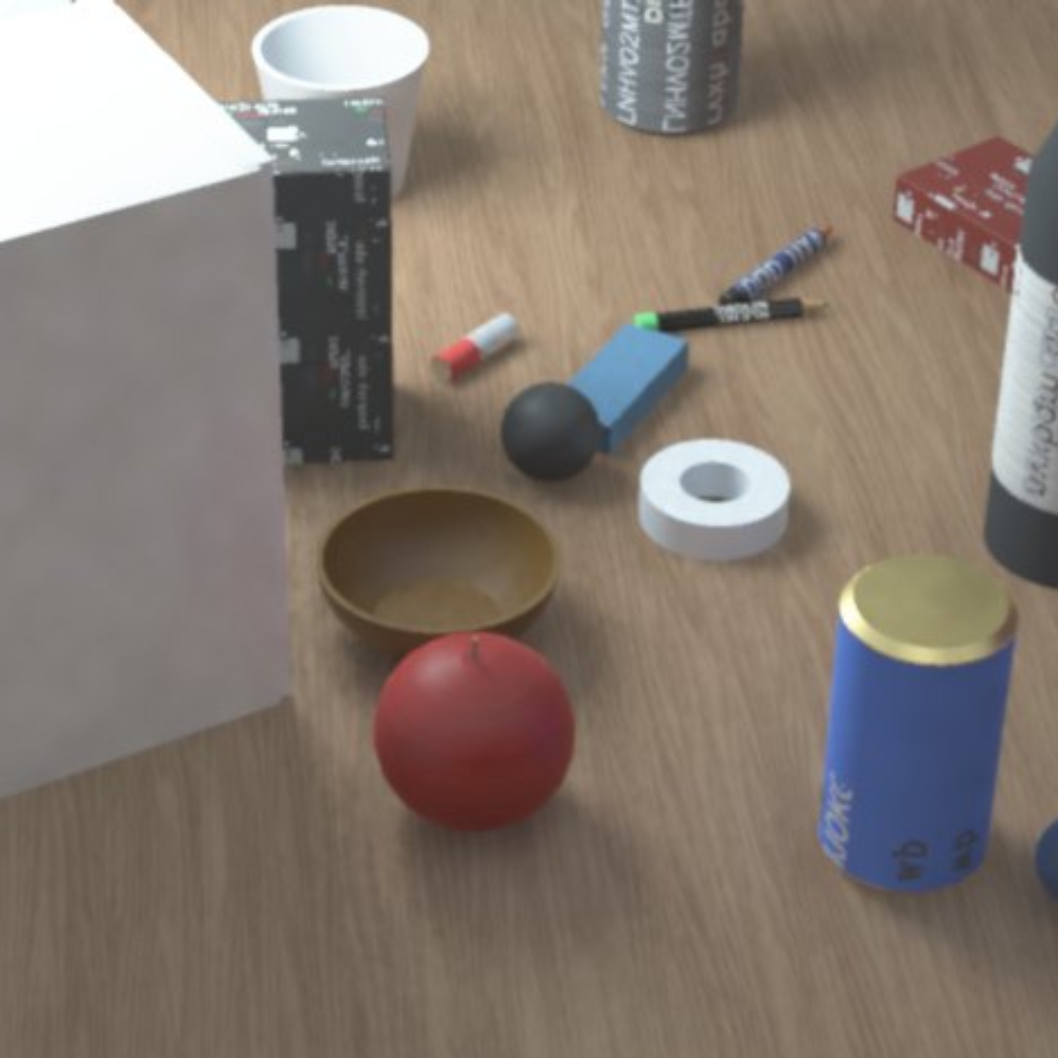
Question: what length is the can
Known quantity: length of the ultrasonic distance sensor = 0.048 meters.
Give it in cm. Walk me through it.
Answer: Distance from the camera ≈ 123.9 cm
Edges: (900, 893), (934, 556)
Size in pixels = √((934 - 900)² + (893 - 556)²) = 339 px
Focal length ≈ 3230 px
Real size = distance from the camera · size in pixels / focal length = 123.9 · 339 / 3230 = 13.0 cm
